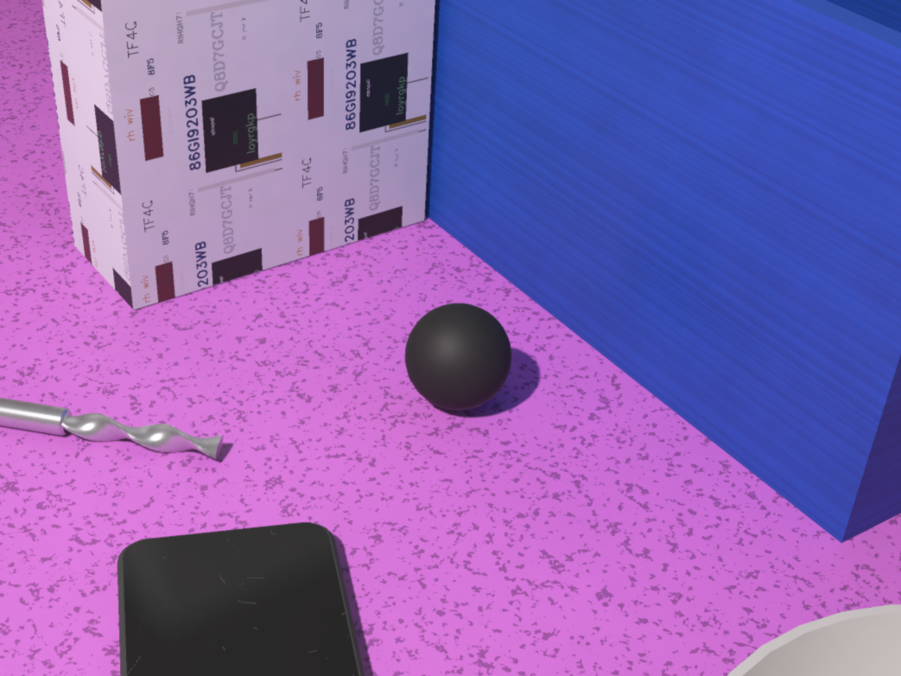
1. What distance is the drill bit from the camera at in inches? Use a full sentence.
The distance from the camera to the drill bit is 19.2 inches.
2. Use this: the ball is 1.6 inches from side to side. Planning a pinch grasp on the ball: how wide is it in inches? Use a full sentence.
Edge to edge, the ball spans 1.6 inches.
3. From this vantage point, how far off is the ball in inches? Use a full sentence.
The ball has a depth from the camera of 19.6 inches.
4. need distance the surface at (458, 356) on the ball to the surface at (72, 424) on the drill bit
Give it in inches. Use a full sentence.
Measured point to point, the surface at (458, 356) on the ball and the surface at (72, 424) on the drill bit are 5.8 inches apart.
